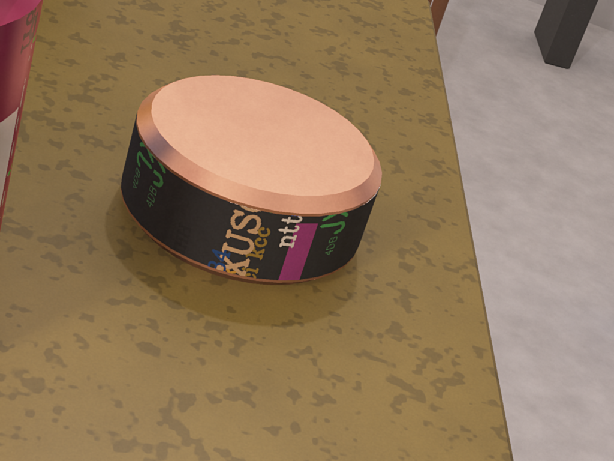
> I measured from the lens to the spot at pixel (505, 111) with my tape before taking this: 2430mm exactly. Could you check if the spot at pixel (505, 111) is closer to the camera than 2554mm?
yes
